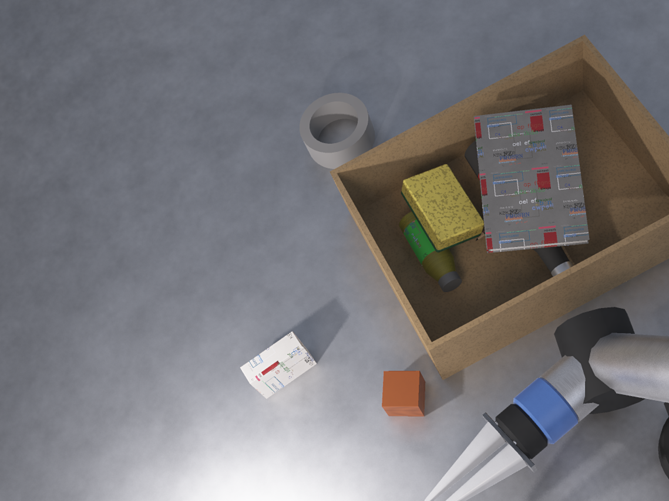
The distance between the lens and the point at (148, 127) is 1518mm.
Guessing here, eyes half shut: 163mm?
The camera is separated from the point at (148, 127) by 1518mm.
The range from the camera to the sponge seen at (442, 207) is 1231mm.
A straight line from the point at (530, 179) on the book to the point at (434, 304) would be 216mm long.
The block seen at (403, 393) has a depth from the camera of 1158mm.
